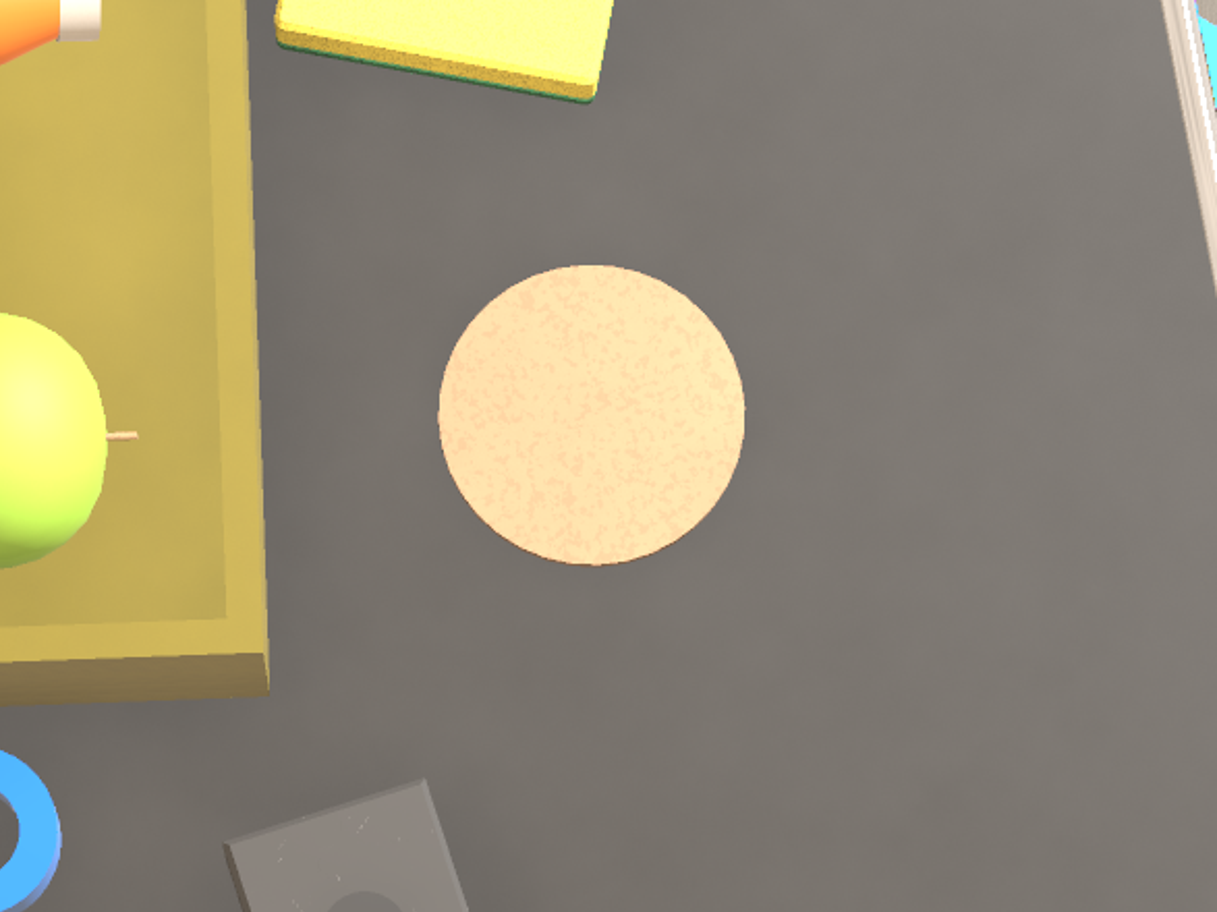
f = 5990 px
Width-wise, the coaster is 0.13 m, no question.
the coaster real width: 0.13 m
